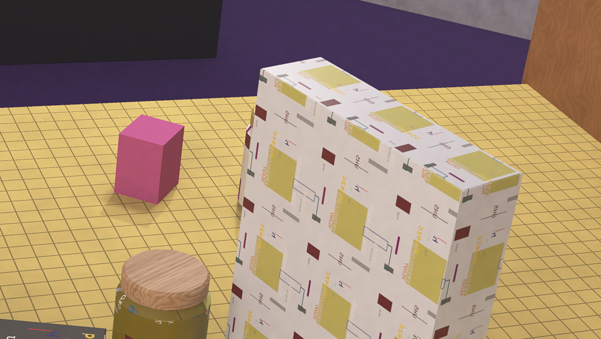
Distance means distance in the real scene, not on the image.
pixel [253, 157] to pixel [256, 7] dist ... 348.7 centimetres
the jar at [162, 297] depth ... 96.4 centimetres
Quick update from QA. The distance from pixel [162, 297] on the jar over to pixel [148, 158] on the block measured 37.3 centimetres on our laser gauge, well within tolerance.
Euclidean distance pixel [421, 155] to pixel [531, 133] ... 77.8 centimetres
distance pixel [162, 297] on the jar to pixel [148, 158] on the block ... 37.3 centimetres
